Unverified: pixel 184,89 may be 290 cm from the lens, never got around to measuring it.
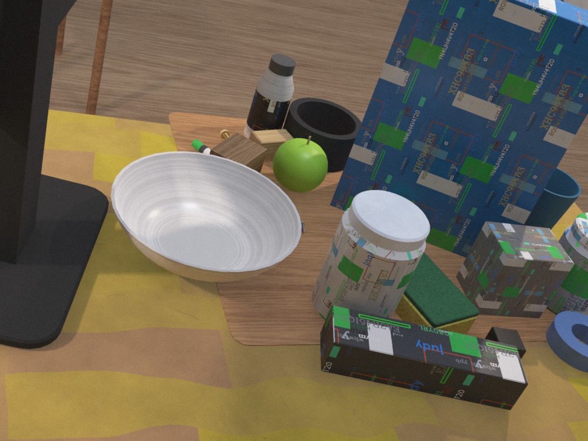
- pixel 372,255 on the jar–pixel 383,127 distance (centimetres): 20.3
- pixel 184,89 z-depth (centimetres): 264.7
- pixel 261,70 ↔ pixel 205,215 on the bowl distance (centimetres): 220.5
